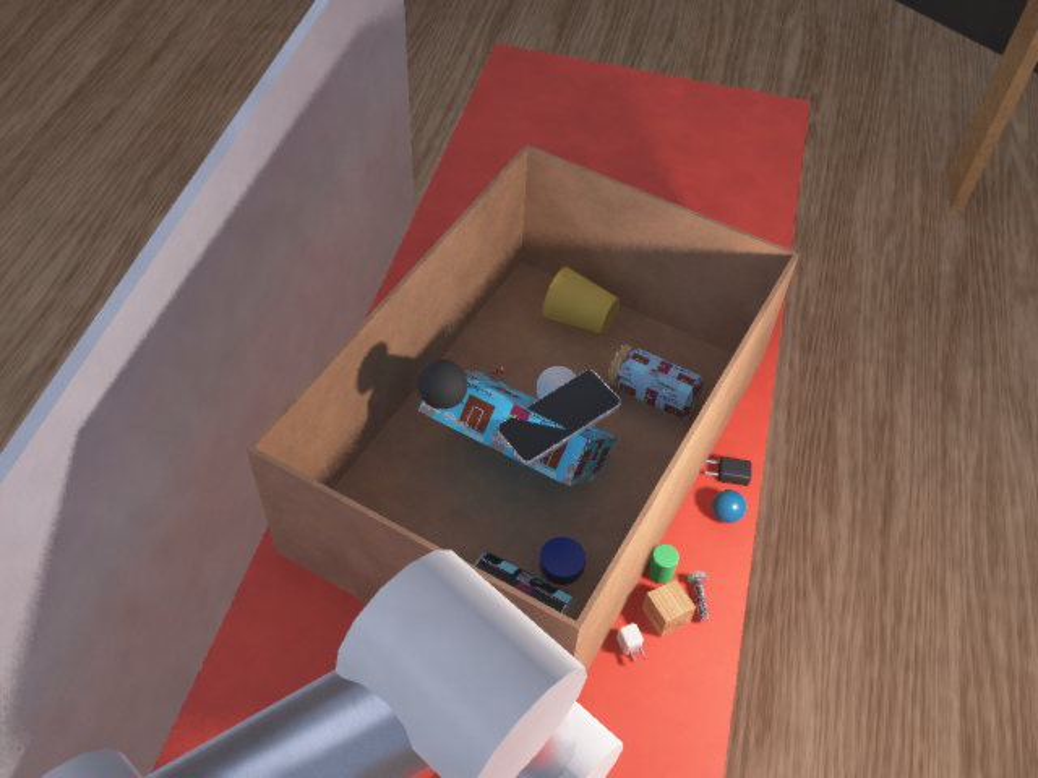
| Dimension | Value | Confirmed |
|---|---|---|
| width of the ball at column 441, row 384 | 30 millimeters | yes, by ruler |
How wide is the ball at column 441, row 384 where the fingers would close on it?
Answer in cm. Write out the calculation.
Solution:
Real size = 3.0 cm (given)
No estimate is needed, so the answer is 3.0 cm.
